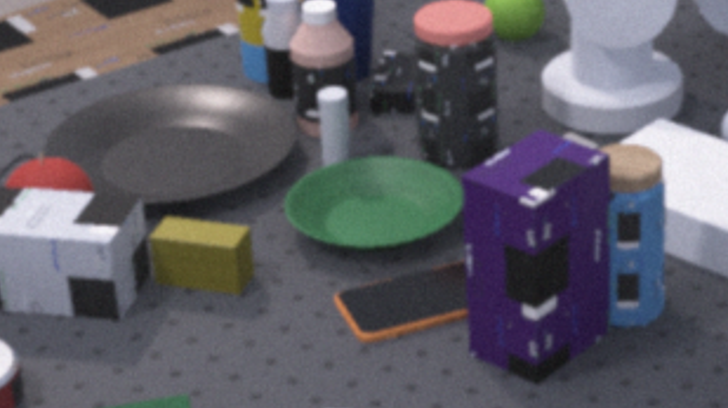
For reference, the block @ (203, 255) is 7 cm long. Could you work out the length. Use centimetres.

7 cm.

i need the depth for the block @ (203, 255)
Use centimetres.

134 cm.

